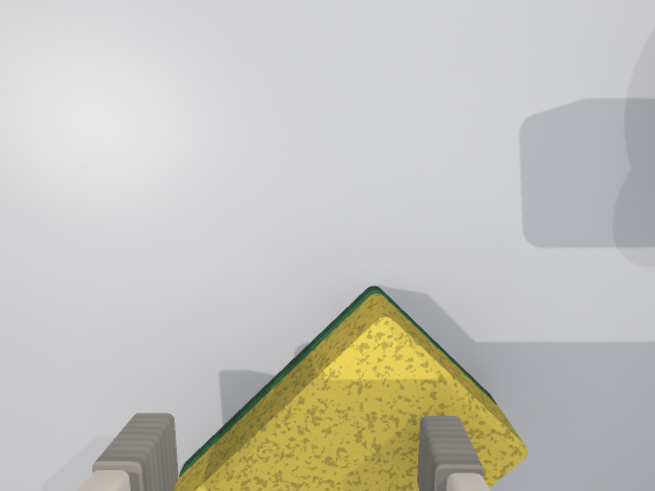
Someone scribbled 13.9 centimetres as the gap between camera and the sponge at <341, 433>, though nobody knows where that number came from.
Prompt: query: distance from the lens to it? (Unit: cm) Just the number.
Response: 10.3

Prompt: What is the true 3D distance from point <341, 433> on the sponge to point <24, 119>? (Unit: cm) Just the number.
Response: 11.3

